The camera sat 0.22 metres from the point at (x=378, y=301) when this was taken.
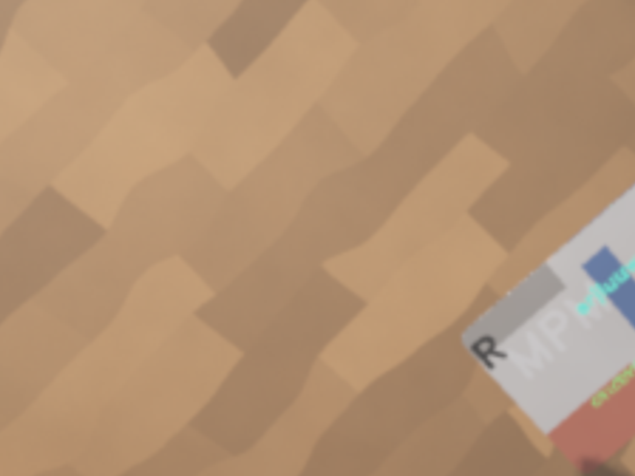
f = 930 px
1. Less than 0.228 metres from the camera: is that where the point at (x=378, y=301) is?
Yes.
